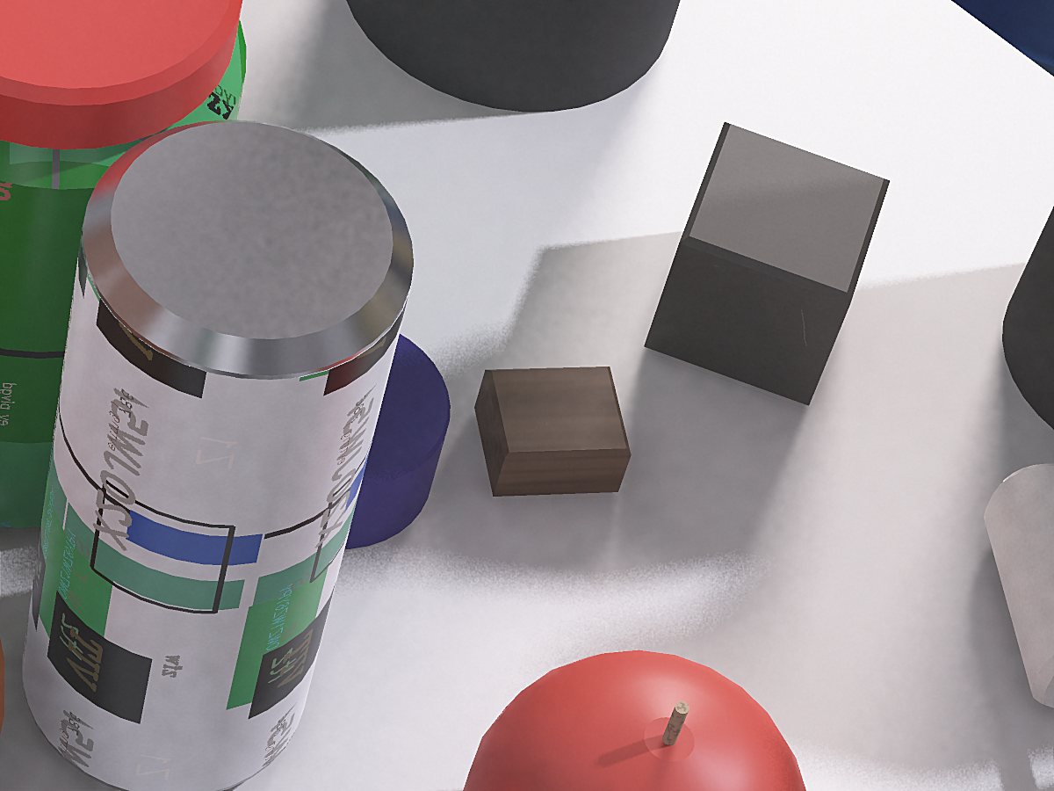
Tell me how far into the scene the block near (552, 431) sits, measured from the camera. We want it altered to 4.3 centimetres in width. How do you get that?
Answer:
Actual size ≈ 2.9 cm
Endpoints: (480, 433), (623, 428)
Size in the image = √((623 - 480)² + (433 - 428)²) = 143 px
Focal length ≈ 3550 px
Distance = focal length × actual size / size in the image = 3550 × 2.9 / 143 = 72.0 cm
